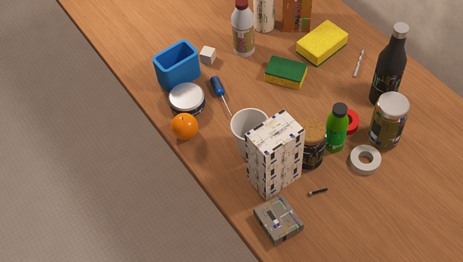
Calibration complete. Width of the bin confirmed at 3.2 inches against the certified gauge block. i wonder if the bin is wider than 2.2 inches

Yes

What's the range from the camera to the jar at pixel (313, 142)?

Depth: 32.4 inches.

